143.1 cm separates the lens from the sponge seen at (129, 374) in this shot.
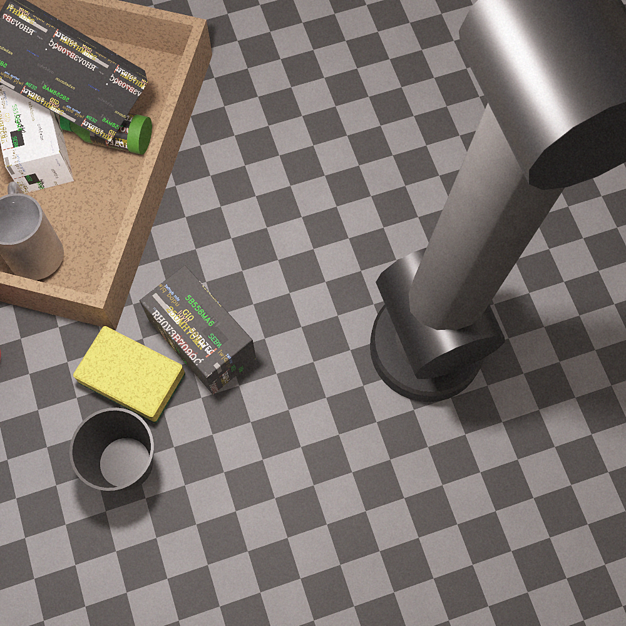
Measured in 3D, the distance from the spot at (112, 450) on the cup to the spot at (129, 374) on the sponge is 11.7 cm.
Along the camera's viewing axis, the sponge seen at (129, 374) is 143.1 cm out.
